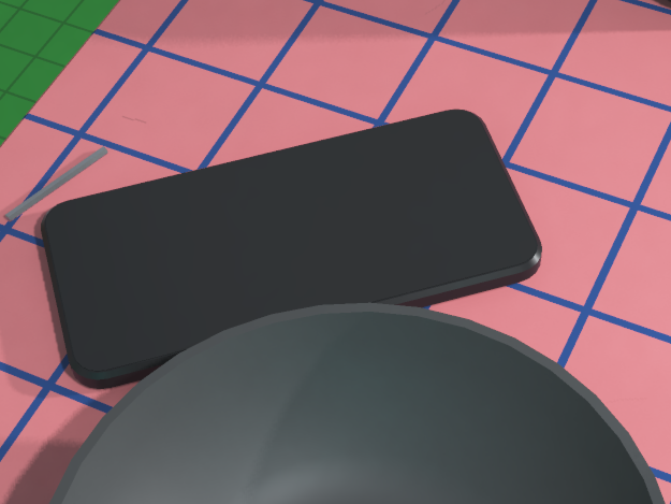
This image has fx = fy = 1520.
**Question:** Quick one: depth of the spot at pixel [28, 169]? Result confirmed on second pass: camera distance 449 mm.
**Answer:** 449 mm.

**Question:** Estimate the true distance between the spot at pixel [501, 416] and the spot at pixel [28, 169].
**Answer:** 169 mm.

